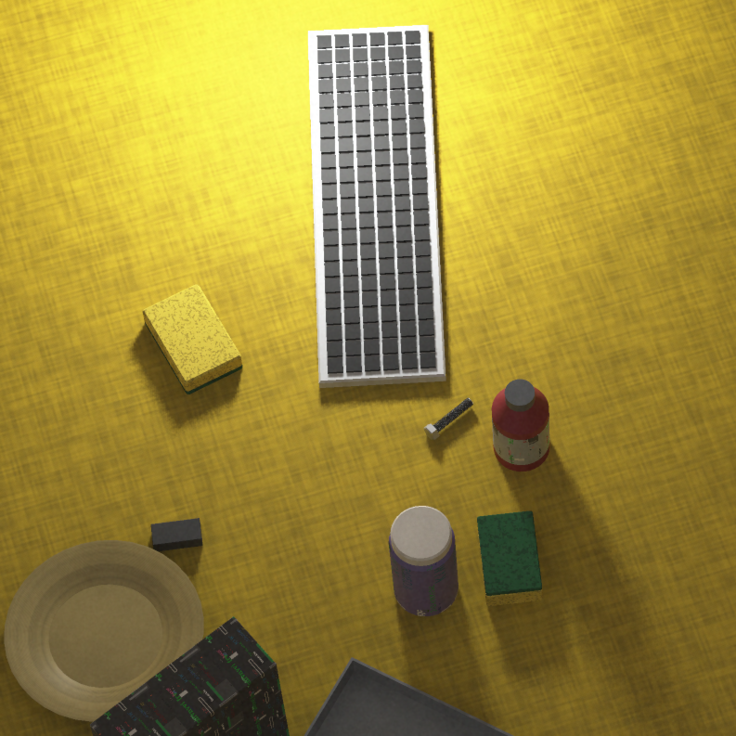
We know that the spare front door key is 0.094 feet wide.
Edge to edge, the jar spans 0.2 feet.
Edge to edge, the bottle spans 0.2 feet.
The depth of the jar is 11.6 feet.
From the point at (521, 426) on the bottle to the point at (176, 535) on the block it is 1.2 feet.
